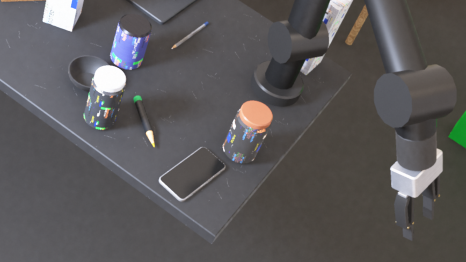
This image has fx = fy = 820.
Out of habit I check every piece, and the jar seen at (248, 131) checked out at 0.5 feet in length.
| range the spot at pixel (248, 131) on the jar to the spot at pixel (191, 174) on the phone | 0.5 feet |
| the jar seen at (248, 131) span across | 0.3 feet |
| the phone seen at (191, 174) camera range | 6.1 feet |
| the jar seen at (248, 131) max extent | 0.5 feet |
